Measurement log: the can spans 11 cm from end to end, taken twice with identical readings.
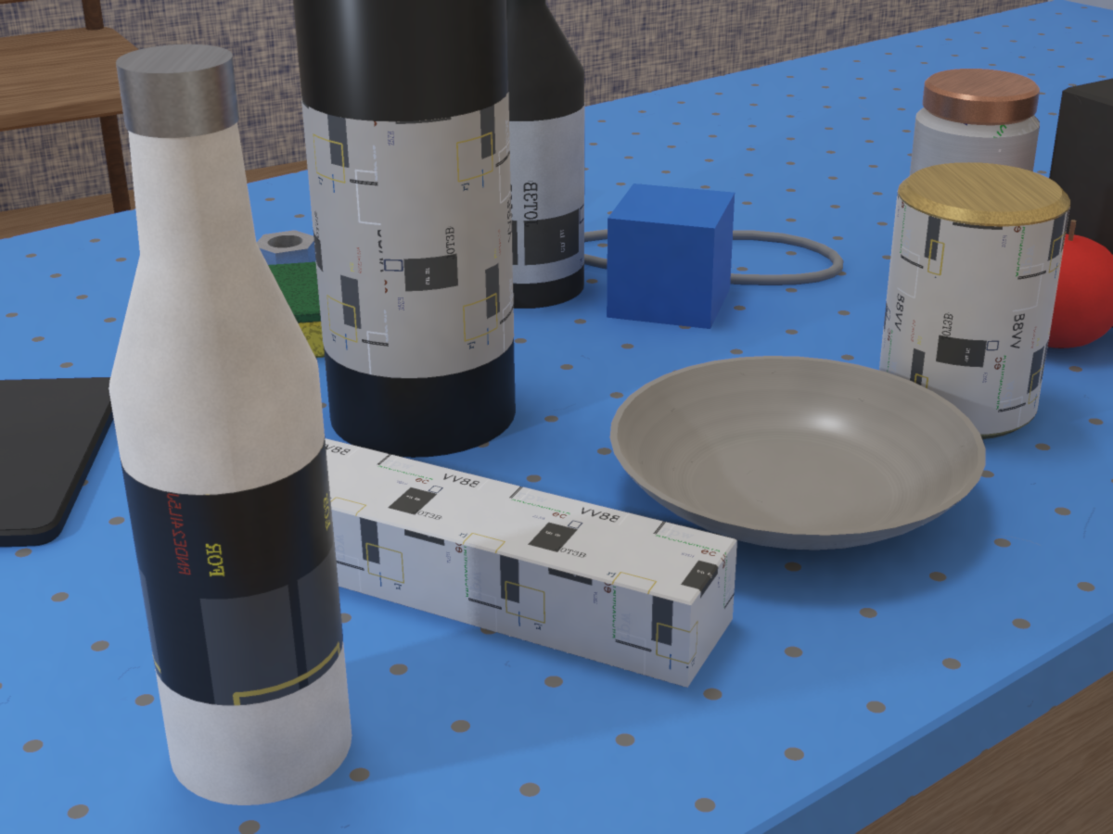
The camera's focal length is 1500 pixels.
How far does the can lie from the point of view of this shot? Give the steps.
Actual size = 11.0 cm (from the question)
Edges: (951, 402), (989, 163)
Apparent size = sqrt((989 - 951)**2 + (402 - 163)**2) = 242 px
Distance = focal length * actual size / apparent size = 1500 * 11.0 / 242 = 68.2 cm
